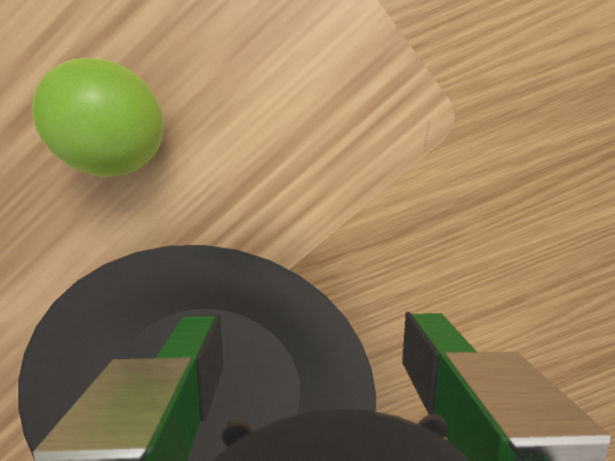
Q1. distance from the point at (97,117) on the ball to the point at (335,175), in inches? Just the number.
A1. 3.8

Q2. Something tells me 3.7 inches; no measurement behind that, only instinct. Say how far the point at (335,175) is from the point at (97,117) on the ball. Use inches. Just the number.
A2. 3.8

